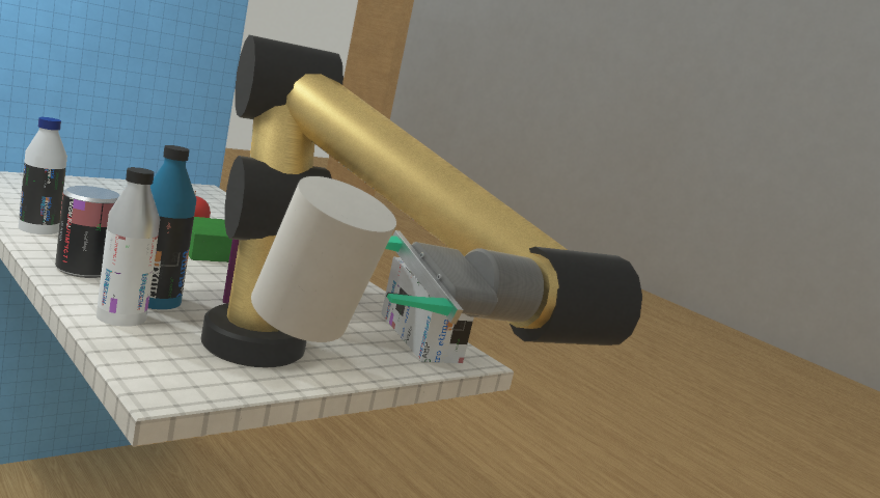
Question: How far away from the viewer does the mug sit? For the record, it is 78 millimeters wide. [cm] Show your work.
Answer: Actual span = 7.8 cm, as given
Opposite edges: (275, 239), (367, 282)
Span in pixels = √((367 - 275)² + (282 - 239)²) = 102 px
Focal length ≈ 810 px
Distance = focal length · actual span / span in pixels = 810 · 7.8 / 102 = 61.9 cm
